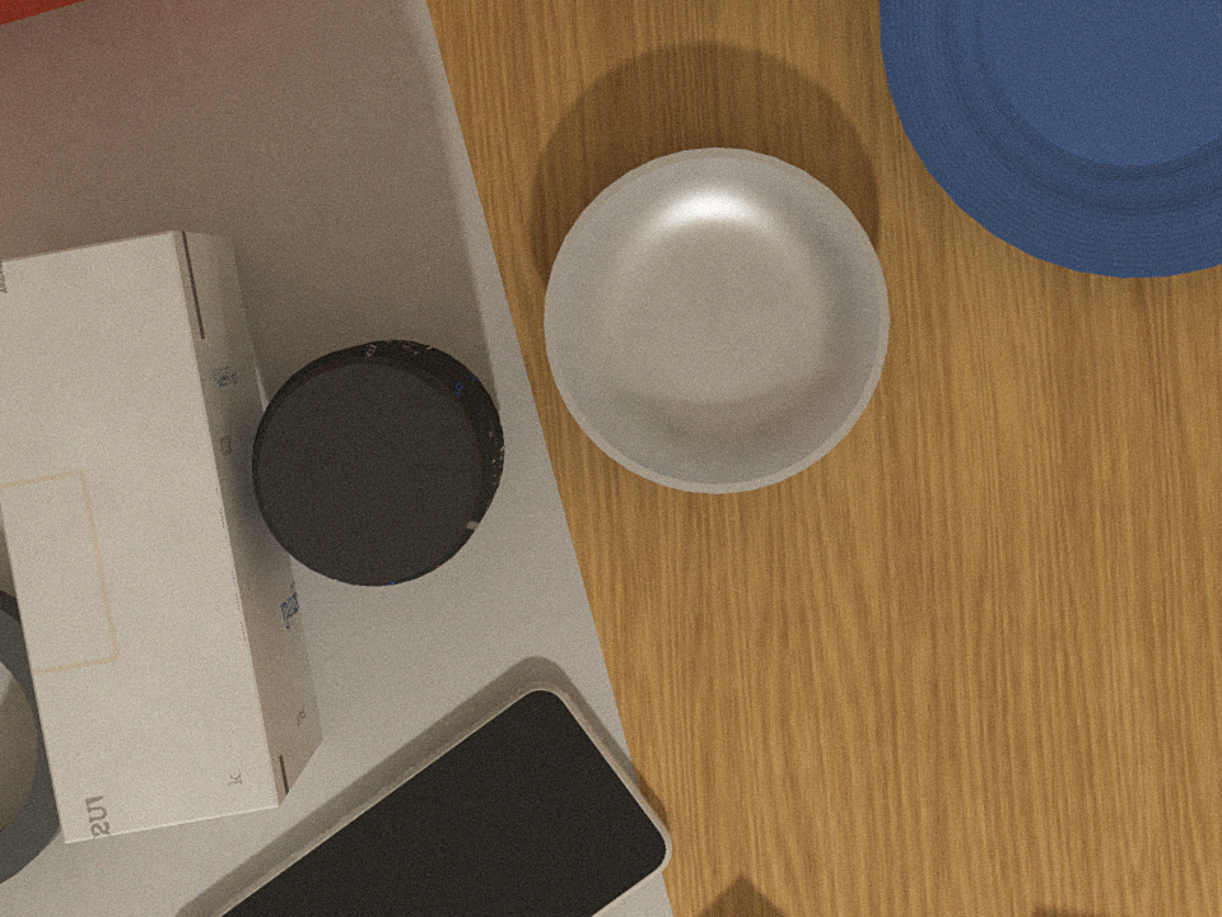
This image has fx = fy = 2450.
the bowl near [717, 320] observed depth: 79.1 cm
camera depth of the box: 69.4 cm
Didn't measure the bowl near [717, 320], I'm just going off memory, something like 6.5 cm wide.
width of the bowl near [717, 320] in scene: 10.8 cm
